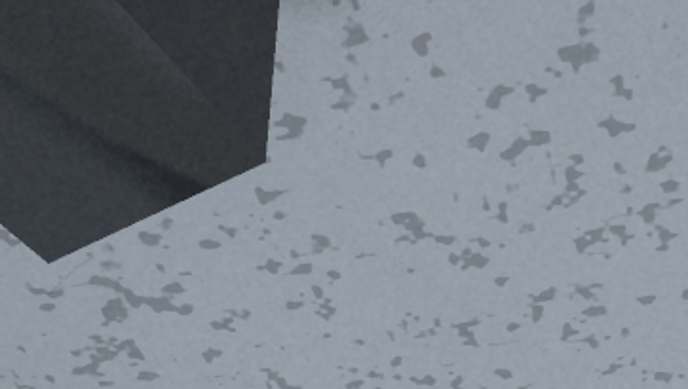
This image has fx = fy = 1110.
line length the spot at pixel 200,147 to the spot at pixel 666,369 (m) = 0.11
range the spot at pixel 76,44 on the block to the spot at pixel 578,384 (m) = 0.12
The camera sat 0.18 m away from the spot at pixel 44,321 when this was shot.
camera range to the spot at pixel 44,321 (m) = 0.18
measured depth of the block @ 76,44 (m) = 0.1
